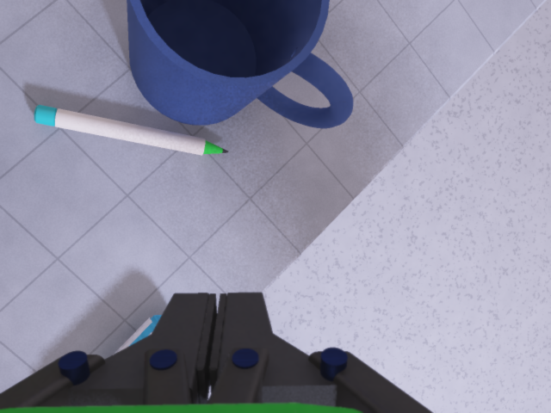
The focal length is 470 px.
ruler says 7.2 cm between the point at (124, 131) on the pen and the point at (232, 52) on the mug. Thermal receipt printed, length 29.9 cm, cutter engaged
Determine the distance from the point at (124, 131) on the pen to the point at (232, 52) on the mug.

7.2 cm

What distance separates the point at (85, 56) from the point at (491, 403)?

144.8 cm

